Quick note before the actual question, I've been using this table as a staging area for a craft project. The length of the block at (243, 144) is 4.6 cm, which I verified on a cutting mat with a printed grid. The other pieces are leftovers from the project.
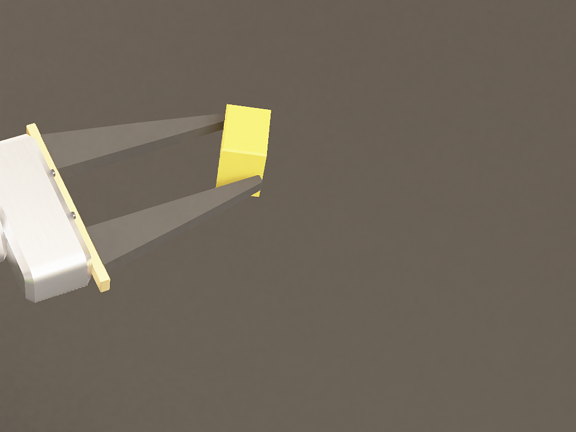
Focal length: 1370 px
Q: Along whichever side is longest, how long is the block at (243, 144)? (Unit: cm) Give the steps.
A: Actual span = 4.6 cm, as given
There's nothing to calculate: the length is 4.6 cm.
